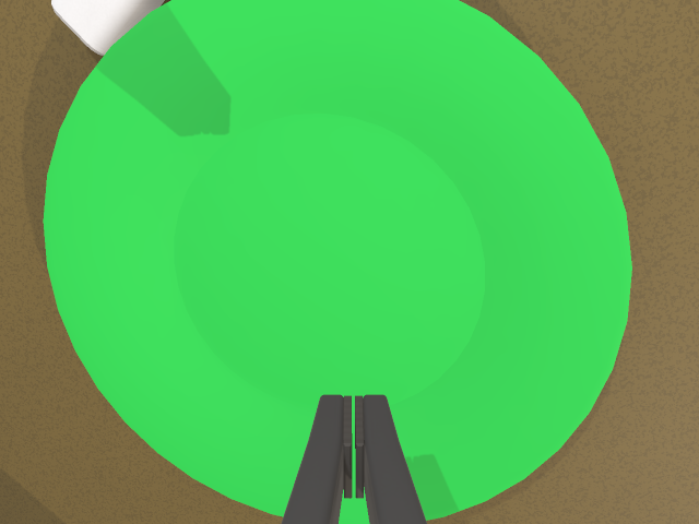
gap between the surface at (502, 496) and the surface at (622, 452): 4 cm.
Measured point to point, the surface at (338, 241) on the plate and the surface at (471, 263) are 4 cm apart.
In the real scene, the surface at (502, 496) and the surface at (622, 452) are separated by 4 cm, point to point.
